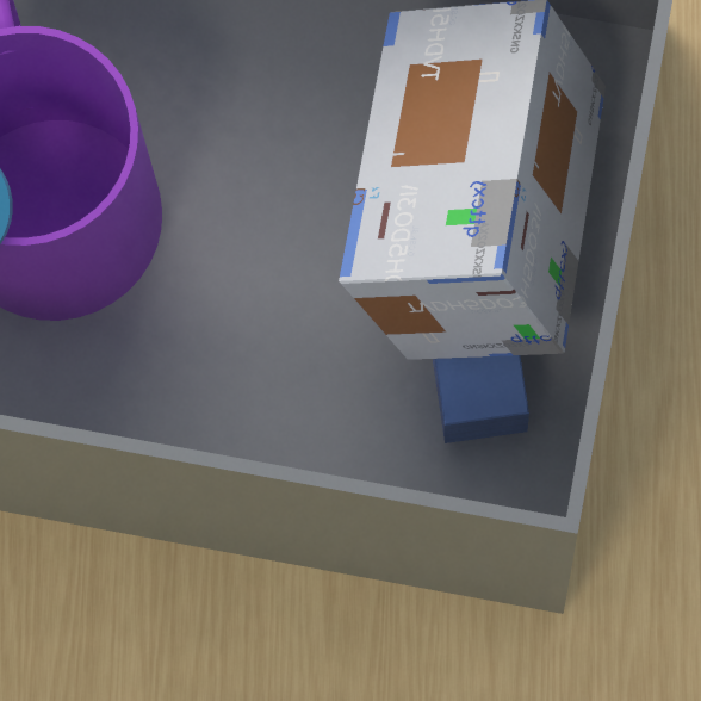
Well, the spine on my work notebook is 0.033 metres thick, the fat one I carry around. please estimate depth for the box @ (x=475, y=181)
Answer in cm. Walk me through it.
Real size ≈ 9.6 cm
Endpoints: (362, 161), (588, 196)
Apparent size = √((588 - 362)² + (196 - 161)²) = 229 px
Focal length ≈ 3420 px
Depth = focal length · real size / apparent size = 3420 · 9.6 / 229 = 143.4 cm
